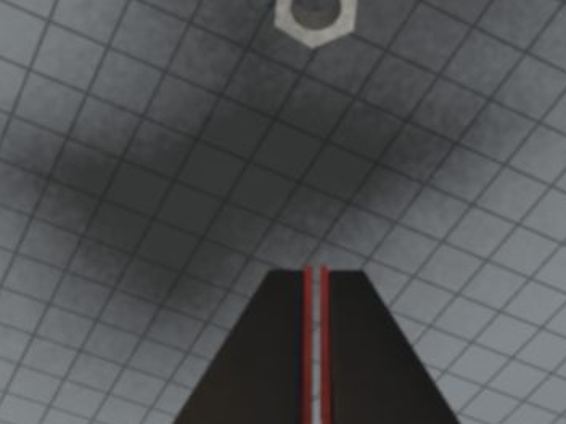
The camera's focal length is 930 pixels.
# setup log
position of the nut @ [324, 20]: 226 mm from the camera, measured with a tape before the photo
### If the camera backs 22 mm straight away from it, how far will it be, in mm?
248

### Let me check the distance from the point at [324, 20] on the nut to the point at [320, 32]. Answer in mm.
5

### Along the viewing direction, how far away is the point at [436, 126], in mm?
251

